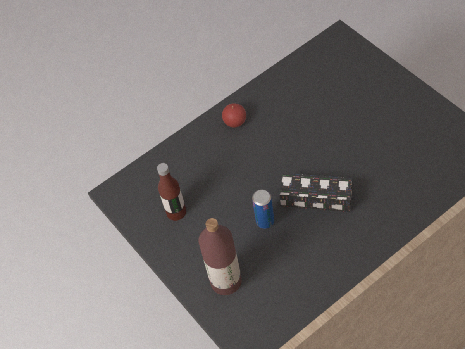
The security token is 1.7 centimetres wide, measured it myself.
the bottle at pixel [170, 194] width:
6 centimetres.
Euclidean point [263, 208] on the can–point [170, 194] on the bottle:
26 centimetres.
